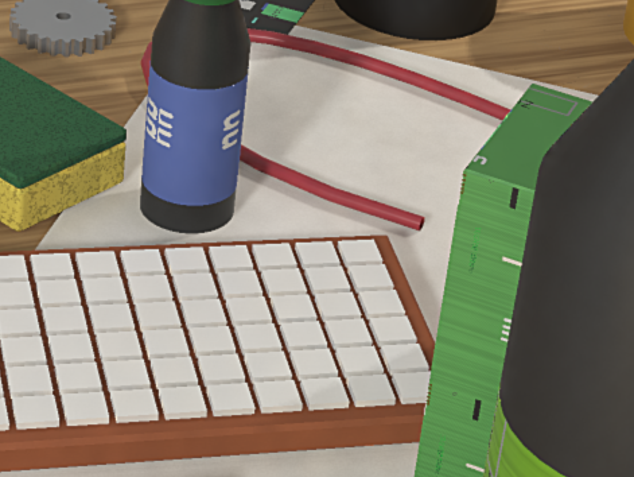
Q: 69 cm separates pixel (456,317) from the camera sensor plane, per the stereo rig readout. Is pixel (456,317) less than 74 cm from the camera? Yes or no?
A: yes
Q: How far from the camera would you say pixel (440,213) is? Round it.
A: Depth: 94 cm.
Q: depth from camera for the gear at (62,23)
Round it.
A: That's 102 cm.
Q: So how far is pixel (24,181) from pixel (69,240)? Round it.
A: 3 cm
